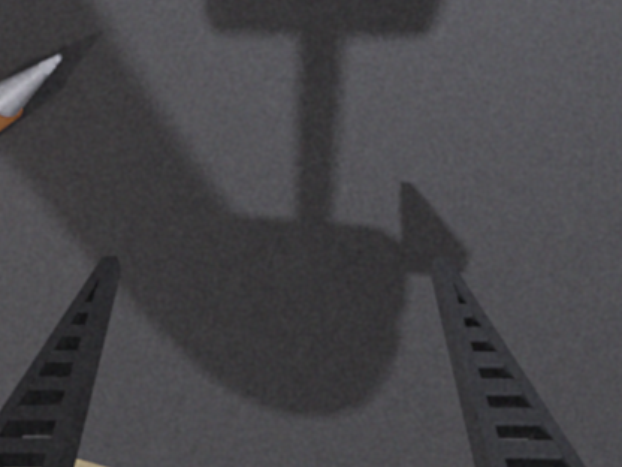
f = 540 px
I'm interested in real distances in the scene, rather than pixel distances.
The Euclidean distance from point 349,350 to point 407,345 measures 0.027 m.
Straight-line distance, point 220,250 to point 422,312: 0.089 m.
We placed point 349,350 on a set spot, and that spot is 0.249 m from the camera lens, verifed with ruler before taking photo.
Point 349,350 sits 0.249 m from the camera.
